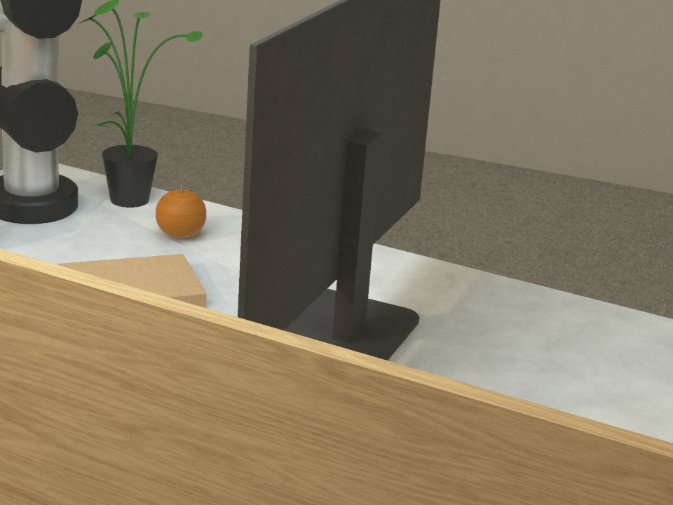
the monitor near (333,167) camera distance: 158.9 centimetres
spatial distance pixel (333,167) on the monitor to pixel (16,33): 61 centimetres
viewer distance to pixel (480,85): 477.6 centimetres
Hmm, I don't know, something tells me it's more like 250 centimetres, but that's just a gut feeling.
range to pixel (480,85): 477.6 centimetres
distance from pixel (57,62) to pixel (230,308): 48.4 centimetres
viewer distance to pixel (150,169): 208.6 centimetres
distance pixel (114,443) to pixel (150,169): 94.4 centimetres
